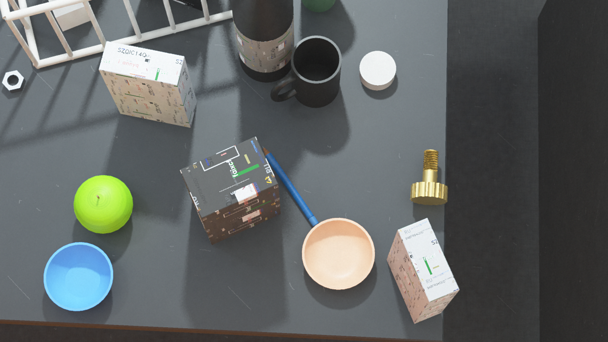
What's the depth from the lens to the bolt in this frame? Approximately 1.48 m.
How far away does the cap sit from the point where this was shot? Approximately 1.55 m.
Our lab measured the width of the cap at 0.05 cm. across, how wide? I think there's been a mix-up: it looks like 0.05 m, not 0.05 cm.
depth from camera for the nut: Approximately 1.56 m.
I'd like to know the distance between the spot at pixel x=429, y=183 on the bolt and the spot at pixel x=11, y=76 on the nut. Approximately 0.58 m.
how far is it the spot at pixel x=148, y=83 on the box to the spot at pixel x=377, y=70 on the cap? Approximately 0.33 m.
